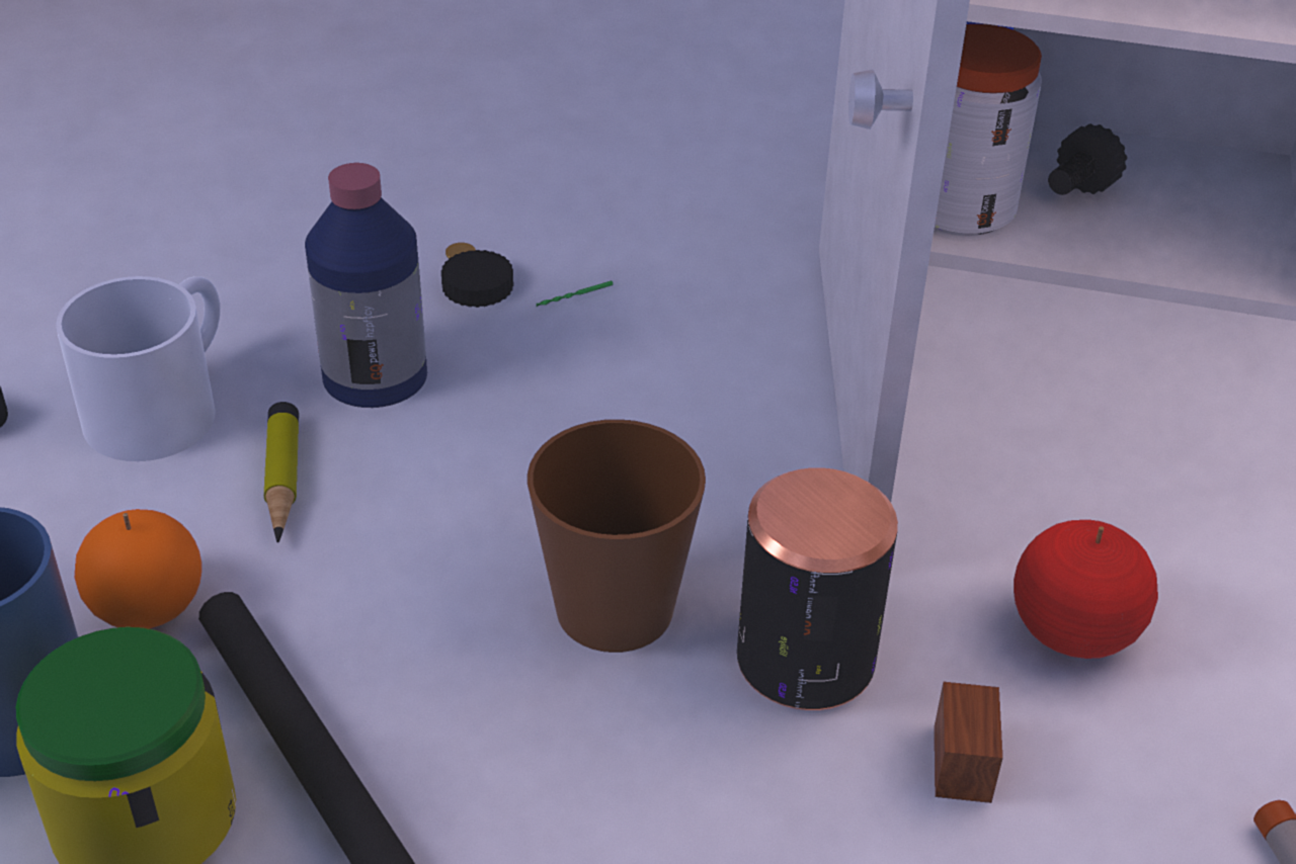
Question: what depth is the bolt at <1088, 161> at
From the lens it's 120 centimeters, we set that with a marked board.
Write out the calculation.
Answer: Distance = 120.0 cm (as stated)
There's nothing to calculate: the depth is 120.0 cm.
